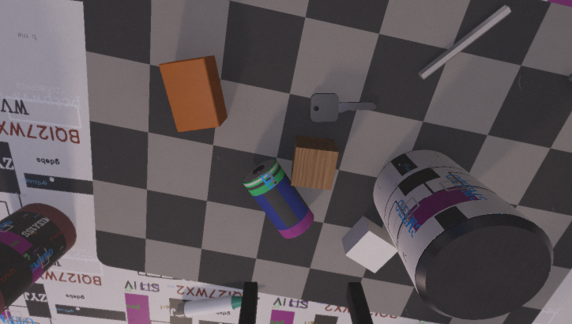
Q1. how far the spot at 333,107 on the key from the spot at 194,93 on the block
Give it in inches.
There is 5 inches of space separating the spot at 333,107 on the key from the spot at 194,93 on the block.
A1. I get 5 inches.

